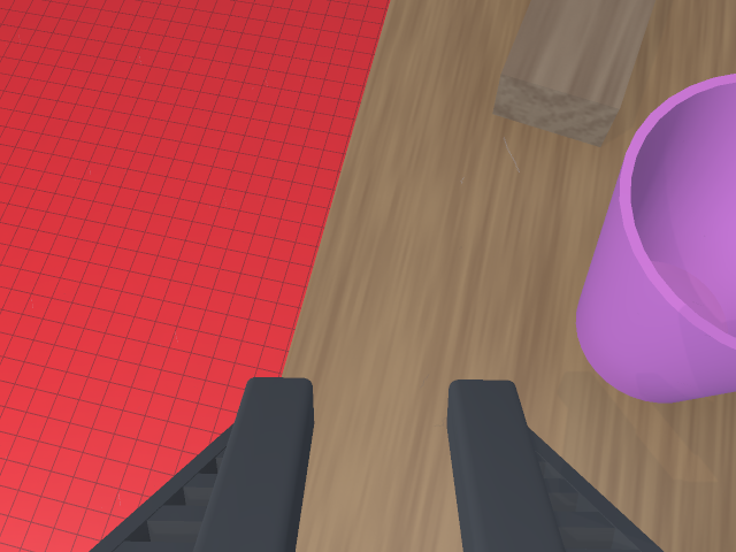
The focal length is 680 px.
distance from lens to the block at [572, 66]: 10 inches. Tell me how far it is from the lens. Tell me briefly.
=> Using the given value, 10 inches.
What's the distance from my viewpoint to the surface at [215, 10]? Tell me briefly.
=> The camera is 48.2 inches from the surface at [215, 10].
